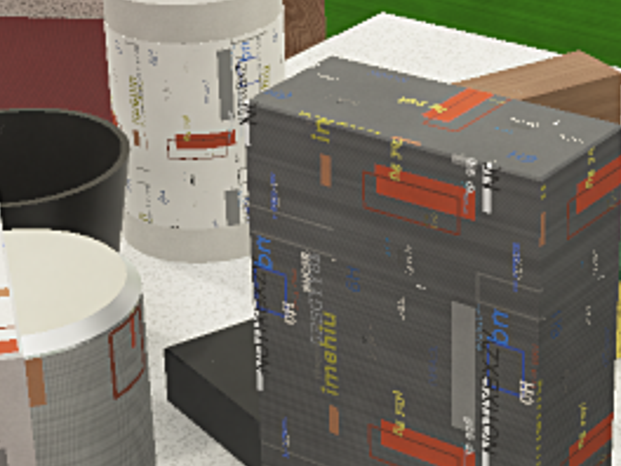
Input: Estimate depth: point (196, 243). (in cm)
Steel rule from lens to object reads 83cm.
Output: The answer is 83cm.
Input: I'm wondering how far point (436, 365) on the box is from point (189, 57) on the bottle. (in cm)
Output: 27cm
